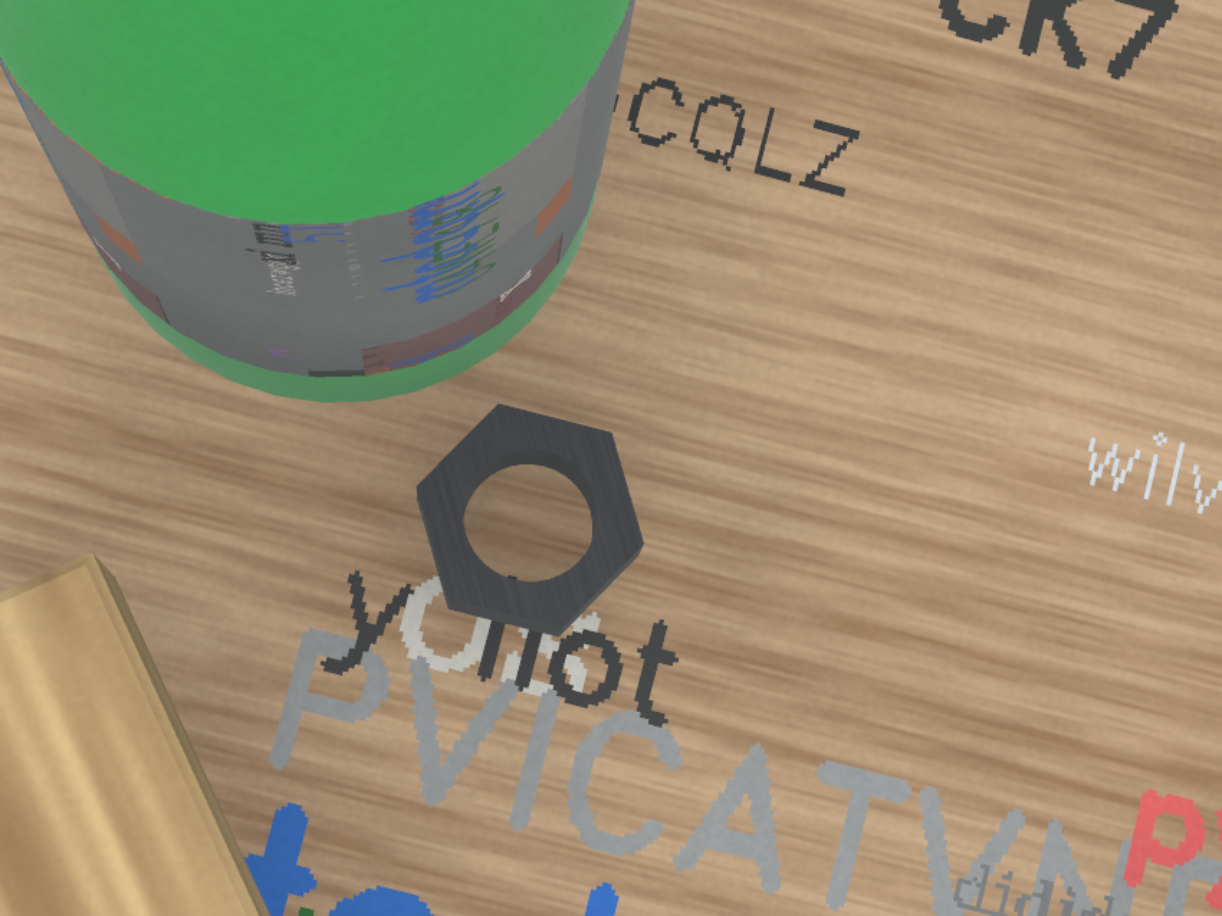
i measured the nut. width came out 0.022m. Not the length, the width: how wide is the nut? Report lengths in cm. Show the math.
True size ≈ 2.2 cm (from the question)
Answer: 2.2 cm
